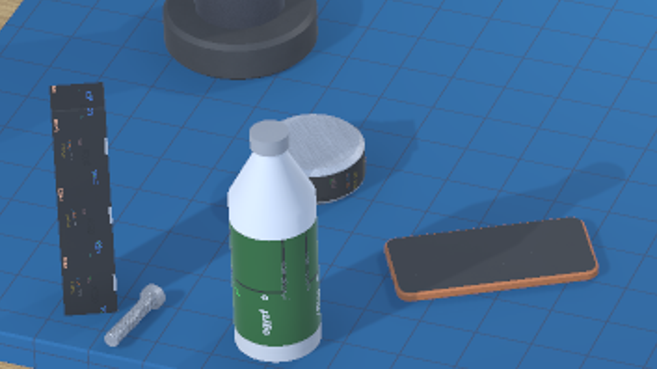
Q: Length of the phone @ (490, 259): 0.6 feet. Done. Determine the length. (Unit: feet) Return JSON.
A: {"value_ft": 0.6}
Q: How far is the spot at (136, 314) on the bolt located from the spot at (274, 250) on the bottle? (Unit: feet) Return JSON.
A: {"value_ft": 0.6}
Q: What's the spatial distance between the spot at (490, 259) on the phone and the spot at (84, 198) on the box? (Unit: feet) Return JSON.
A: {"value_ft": 1.3}
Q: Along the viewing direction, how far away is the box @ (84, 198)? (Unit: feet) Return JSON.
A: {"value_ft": 17.7}
